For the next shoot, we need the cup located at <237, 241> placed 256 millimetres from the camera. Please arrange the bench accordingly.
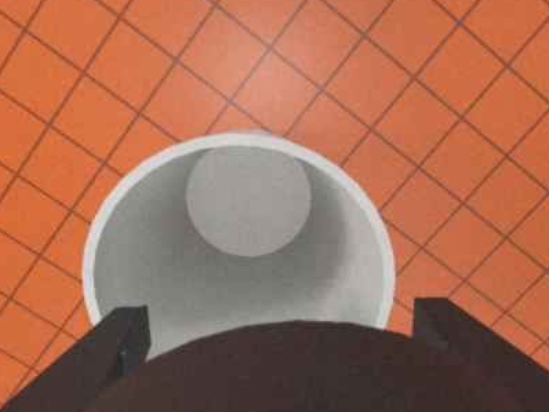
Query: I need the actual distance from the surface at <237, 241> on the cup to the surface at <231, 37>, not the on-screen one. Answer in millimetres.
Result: 88 mm
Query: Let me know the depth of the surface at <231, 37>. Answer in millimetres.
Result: 198 mm
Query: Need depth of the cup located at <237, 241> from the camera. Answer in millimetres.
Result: 222 mm
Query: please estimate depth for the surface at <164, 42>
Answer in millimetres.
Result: 198 mm
